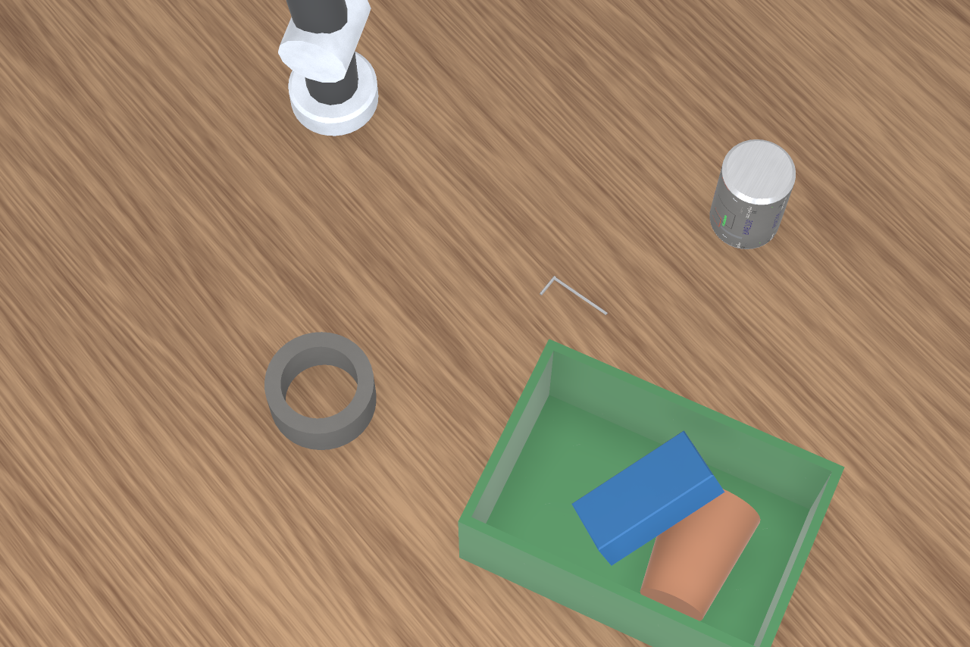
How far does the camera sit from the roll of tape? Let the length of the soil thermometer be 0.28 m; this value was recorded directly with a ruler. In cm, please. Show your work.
Actual size ≈ 10.5 cm
Opposite edges: (268, 404), (373, 377)
Size in pixels = √((373 - 268)² + (404 - 377)²) = 108 px
Focal length ≈ 1750 px
Distance = focal length × actual size / size in pixels = 1750 × 10.5 / 108 = 170.1 cm
